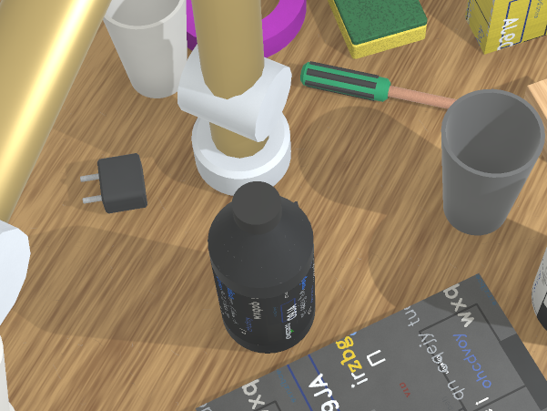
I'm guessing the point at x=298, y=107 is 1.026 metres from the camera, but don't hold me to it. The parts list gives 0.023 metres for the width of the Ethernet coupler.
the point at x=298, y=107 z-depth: 0.953 metres
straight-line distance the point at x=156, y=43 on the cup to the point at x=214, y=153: 0.091 metres
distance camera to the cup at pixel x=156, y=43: 0.886 metres
